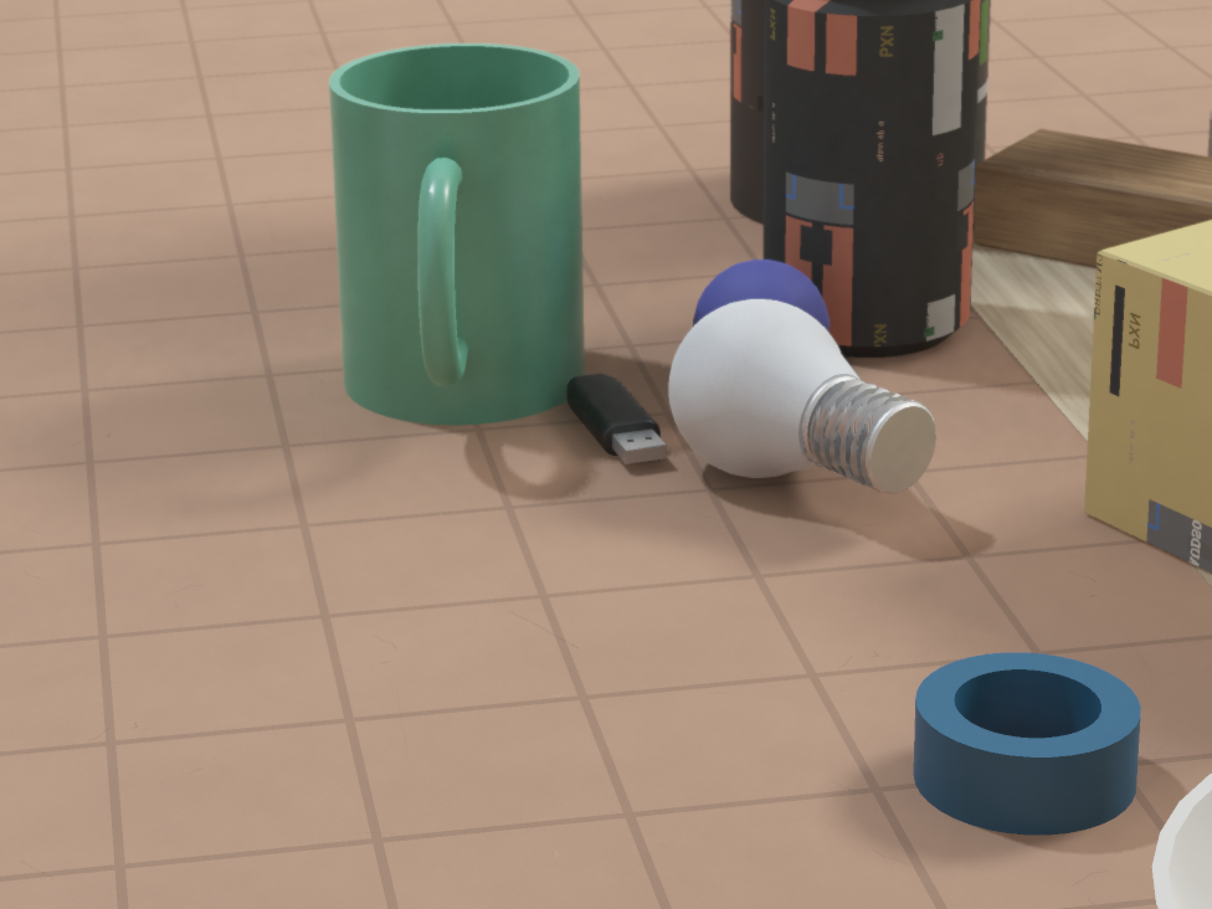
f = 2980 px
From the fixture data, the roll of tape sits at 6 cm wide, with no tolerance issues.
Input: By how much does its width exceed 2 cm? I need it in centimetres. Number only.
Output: 4
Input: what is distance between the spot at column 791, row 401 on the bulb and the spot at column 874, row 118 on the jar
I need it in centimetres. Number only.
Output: 15
